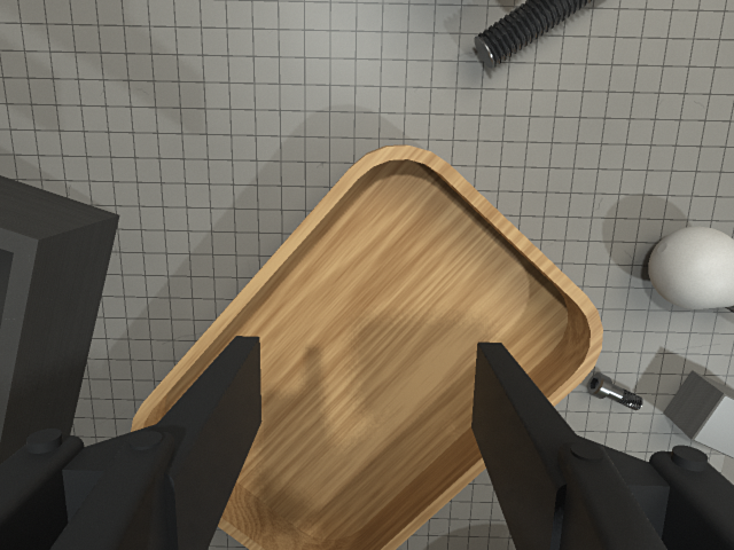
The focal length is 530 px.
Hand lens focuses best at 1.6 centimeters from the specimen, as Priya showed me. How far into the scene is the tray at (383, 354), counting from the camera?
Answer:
Its depth is about 27.3 centimeters.
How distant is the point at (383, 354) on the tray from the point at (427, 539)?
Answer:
I'd say 11.9 centimeters.
